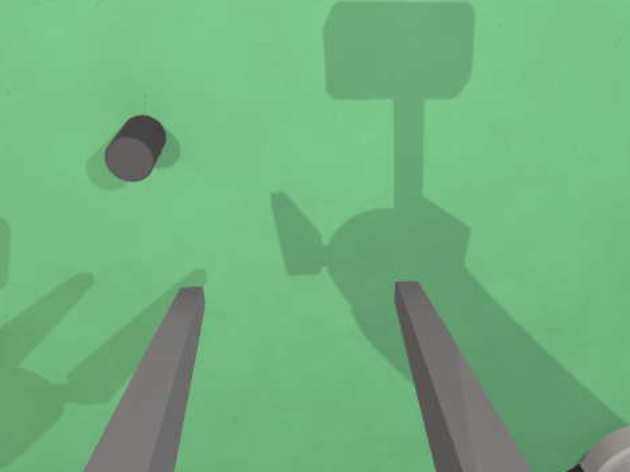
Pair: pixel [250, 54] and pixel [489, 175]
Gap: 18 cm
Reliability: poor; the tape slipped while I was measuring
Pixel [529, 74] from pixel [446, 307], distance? 16.6 cm.
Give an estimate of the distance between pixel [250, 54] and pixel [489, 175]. 16 cm.
